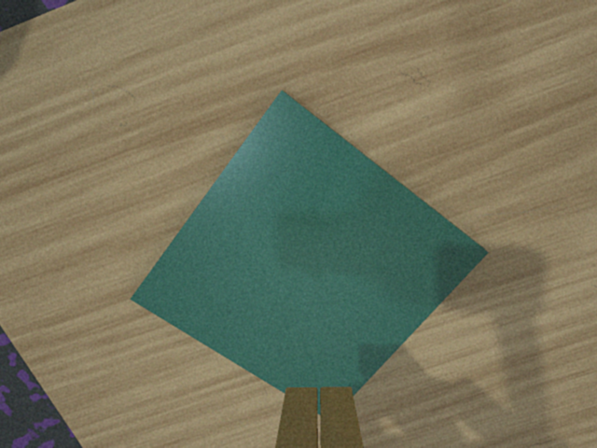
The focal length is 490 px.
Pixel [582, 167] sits 17 cm from the camera.
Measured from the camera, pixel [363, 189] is 17 cm away.
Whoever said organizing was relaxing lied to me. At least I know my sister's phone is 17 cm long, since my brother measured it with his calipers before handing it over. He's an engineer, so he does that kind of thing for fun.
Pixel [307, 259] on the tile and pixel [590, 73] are 12 cm apart.
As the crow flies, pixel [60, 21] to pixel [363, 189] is 11 cm.
